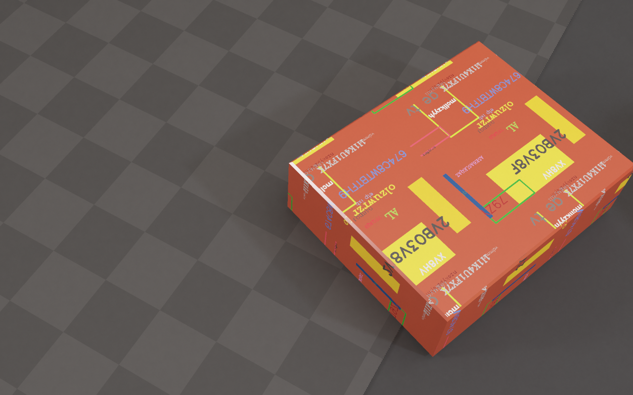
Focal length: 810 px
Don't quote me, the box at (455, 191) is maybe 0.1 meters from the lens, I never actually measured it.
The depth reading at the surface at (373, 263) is 0.25 meters.
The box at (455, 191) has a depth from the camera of 0.26 meters.
